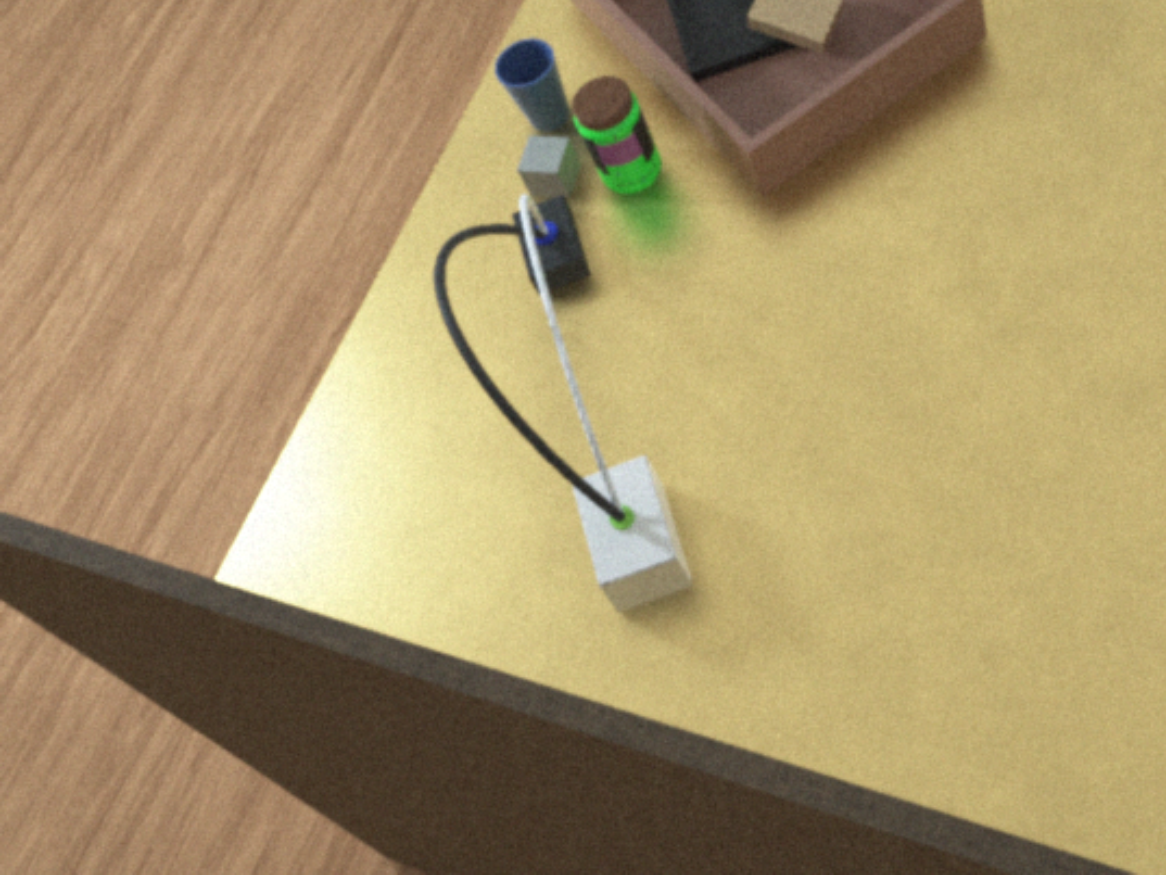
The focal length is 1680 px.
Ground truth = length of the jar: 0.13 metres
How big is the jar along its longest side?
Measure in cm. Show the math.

True size ≈ 13.0 cm (as stated)
No estimate is needed, so the answer is 13.0 cm.
